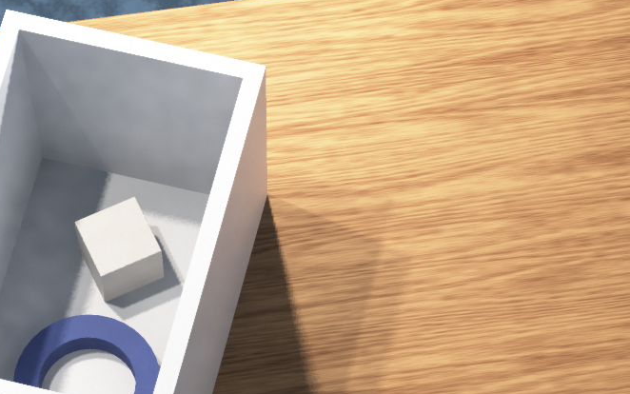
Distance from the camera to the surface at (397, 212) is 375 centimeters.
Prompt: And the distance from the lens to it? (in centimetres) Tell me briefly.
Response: 375 centimeters from the camera.

